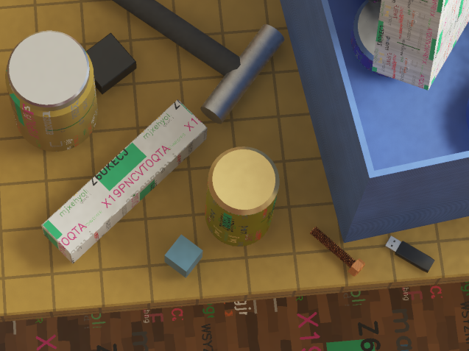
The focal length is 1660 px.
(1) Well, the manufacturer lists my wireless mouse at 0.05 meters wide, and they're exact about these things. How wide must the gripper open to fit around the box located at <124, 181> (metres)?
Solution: ~0.05 meters.
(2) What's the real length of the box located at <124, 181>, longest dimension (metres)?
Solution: ~0.19 meters.
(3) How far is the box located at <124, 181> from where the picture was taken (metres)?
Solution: ~1.61 meters.
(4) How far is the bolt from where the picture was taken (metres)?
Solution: ~1.61 meters.
